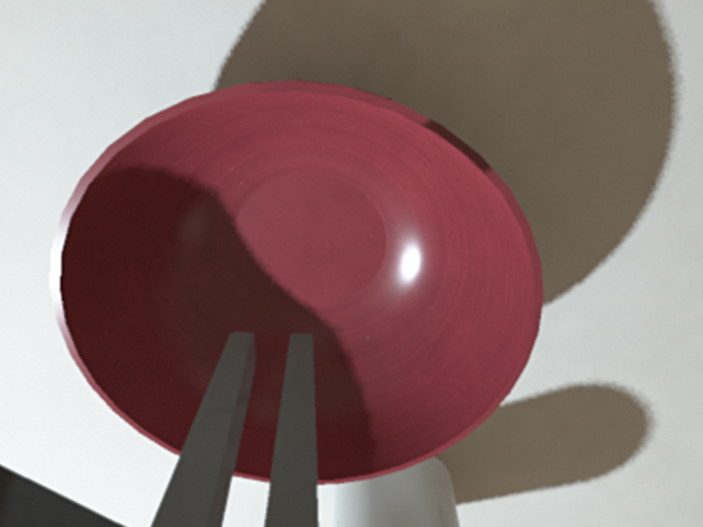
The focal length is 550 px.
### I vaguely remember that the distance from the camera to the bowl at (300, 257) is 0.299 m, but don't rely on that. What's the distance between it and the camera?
Depth: 0.262 m.

